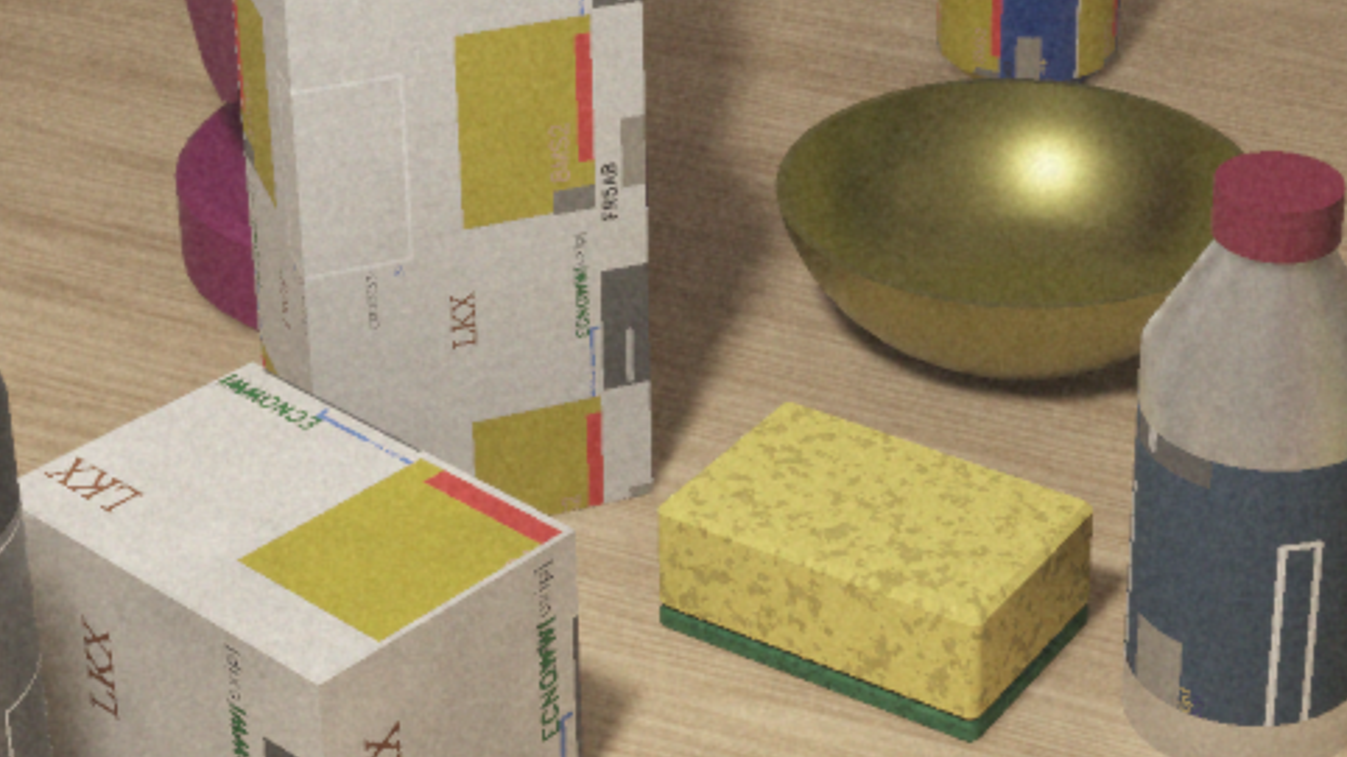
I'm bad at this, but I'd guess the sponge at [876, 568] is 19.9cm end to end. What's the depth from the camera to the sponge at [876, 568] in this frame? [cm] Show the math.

True span ≈ 10.6 cm
Opposite edges: (670, 500), (1072, 637)
Span in pixels = √((1072 - 670)² + (637 - 500)²) = 425 px
Focal length ≈ 3160 px
Distance from the camera = focal length · true span / span in pixels = 3160 · 10.6 / 425 = 78.8 cm
